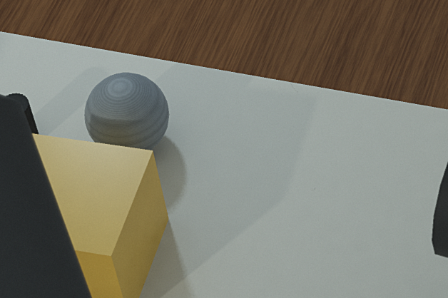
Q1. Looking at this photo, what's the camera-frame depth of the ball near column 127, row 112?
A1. 823 mm

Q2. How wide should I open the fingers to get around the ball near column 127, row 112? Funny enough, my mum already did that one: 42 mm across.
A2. 42 mm

